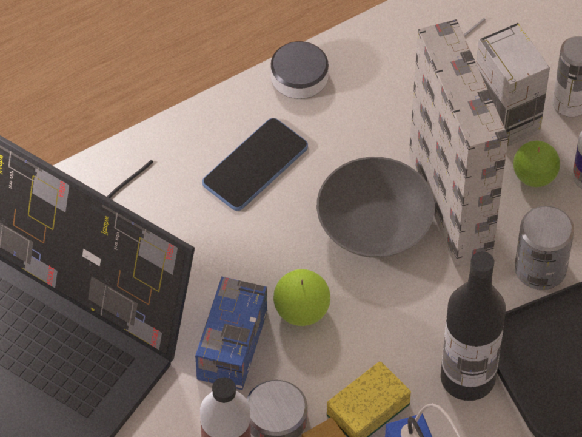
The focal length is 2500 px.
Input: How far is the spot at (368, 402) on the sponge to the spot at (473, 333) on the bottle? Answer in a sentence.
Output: A string stretched from the spot at (368, 402) on the sponge to the spot at (473, 333) on the bottle would measure 0.2m.
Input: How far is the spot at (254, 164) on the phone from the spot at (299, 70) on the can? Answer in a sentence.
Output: The Euclidean distance from the spot at (254, 164) on the phone to the spot at (299, 70) on the can measures 0.16m.
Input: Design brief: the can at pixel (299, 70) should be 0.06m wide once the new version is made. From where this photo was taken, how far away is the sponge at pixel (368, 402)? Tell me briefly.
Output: The sponge at pixel (368, 402) is at a depth of 3.36m.
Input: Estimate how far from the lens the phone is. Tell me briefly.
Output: The distance from the camera to the phone is 3.6m.
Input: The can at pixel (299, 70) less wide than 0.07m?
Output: no
